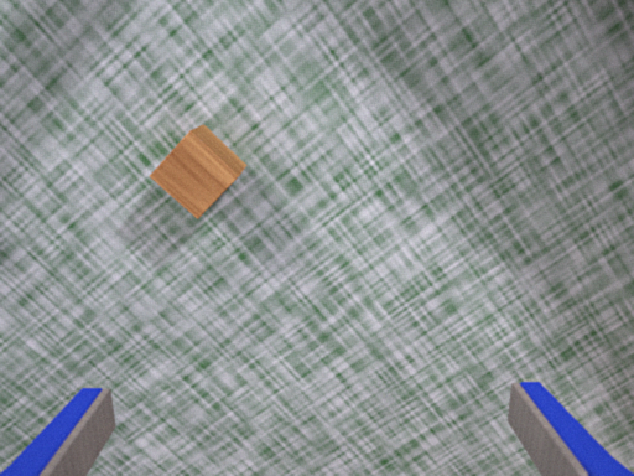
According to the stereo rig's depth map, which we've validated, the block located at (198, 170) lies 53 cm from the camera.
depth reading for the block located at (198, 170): 53 cm
